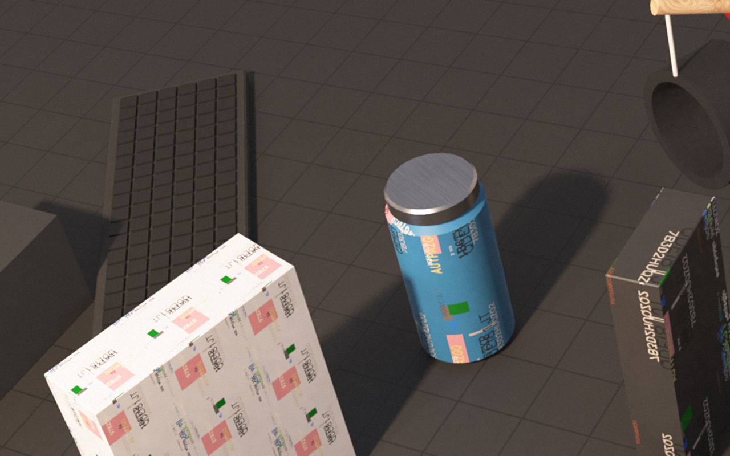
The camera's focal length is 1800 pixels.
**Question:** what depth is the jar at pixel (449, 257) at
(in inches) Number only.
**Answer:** 49.9

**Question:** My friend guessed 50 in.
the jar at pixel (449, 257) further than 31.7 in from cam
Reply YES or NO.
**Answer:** YES

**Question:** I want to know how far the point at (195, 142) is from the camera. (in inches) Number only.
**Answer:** 63.5

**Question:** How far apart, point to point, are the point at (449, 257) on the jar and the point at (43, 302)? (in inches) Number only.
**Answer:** 14.4

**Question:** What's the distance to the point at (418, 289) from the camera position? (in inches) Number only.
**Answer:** 51.1

